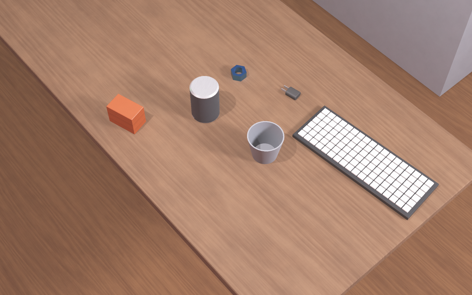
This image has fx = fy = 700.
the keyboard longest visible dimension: 0.36 m
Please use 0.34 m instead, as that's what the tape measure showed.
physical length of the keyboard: 0.34 m
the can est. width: 0.07 m
